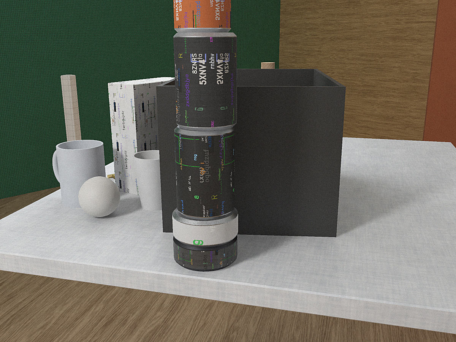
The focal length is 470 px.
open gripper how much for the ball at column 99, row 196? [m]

0.064

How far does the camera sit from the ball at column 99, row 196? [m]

0.737

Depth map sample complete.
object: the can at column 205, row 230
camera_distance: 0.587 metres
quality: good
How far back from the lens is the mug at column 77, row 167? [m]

0.823

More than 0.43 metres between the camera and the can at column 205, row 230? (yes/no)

Yes

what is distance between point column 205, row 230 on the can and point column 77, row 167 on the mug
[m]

0.344

